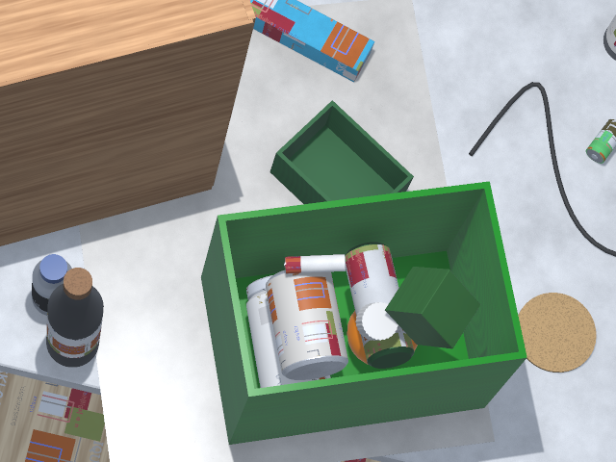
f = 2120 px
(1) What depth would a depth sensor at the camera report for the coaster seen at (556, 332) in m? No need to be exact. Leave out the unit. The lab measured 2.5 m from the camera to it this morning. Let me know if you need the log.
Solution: 2.5
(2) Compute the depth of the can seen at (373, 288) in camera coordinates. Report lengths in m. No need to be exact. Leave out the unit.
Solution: 2.3
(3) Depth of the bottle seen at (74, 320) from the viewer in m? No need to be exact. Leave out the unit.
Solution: 2.3
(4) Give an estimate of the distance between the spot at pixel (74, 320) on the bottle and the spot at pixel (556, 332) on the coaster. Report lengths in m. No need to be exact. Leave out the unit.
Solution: 0.6
